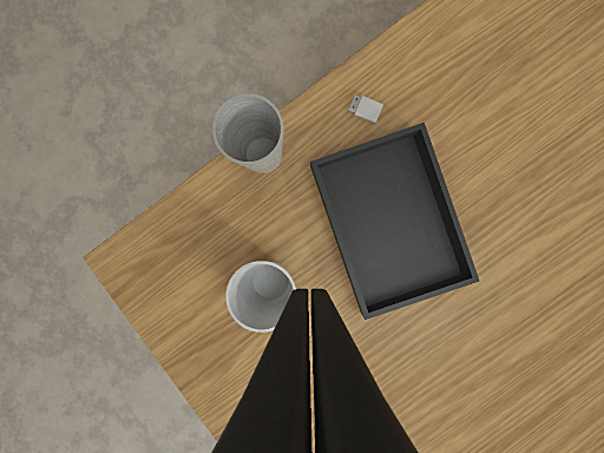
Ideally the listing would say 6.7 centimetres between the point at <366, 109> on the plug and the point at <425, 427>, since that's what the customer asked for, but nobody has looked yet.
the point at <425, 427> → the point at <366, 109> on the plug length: 44.8 centimetres
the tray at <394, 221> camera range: 38.5 centimetres
